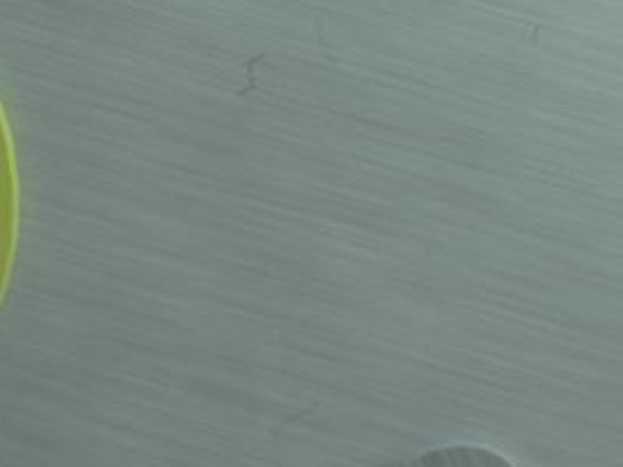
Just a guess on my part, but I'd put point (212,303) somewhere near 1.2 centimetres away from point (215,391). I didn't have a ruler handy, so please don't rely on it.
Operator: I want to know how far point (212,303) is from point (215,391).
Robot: 1.5 centimetres
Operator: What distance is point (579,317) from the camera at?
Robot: 20.9 centimetres
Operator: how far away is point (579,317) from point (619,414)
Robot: 1.8 centimetres
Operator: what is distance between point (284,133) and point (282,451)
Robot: 5.4 centimetres
